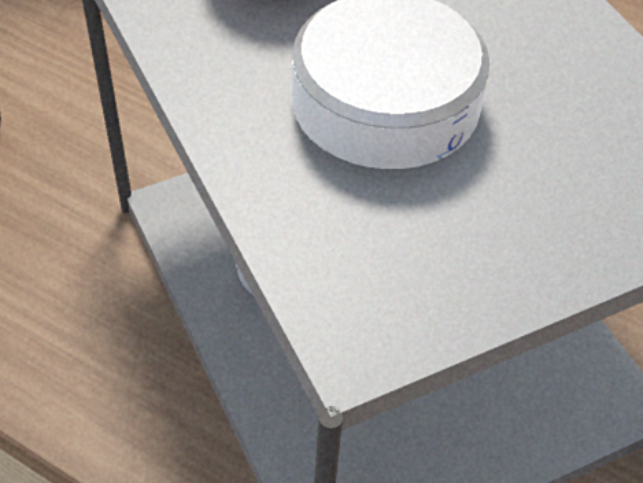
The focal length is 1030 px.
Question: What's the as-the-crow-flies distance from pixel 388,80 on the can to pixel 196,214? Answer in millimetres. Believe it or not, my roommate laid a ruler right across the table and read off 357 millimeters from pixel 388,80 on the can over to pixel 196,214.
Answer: 357 millimeters

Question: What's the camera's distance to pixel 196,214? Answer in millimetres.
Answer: 895 millimeters

